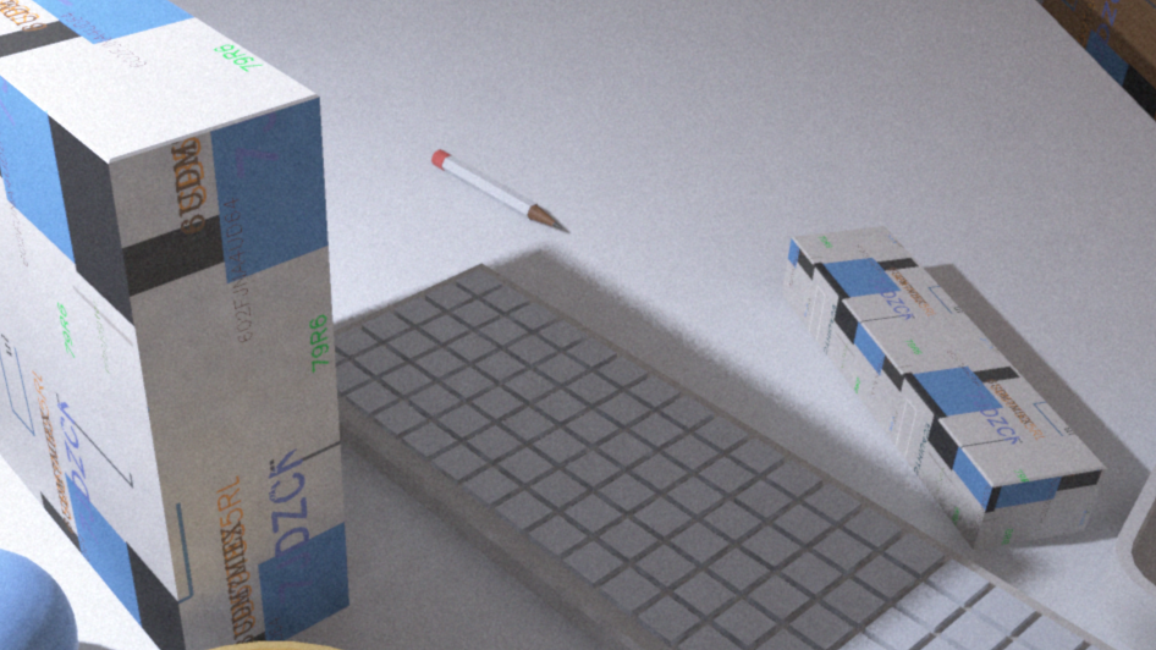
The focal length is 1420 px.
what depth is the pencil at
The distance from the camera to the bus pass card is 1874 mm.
775 mm
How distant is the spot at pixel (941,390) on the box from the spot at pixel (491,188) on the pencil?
283 mm
